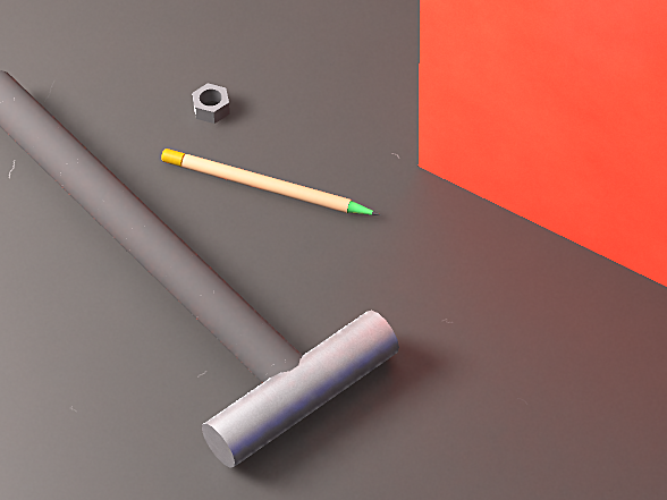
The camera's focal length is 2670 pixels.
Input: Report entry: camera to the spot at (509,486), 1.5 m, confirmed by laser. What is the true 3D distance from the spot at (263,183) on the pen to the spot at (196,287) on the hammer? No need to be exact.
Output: About 0.1 m
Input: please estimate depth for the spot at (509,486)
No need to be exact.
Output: 1.5 m
